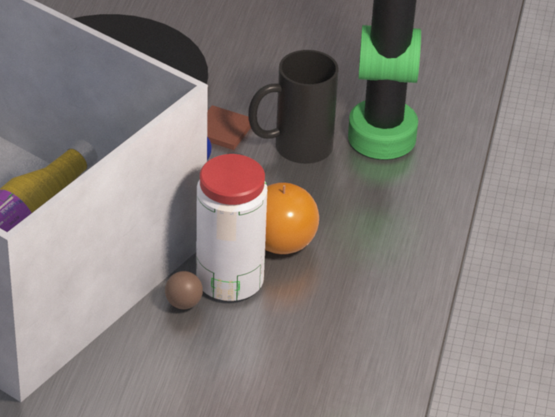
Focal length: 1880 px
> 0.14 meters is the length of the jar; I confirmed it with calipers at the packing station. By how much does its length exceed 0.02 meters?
0.12 meters
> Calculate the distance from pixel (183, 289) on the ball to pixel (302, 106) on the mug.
about 0.25 meters
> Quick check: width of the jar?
about 0.06 meters
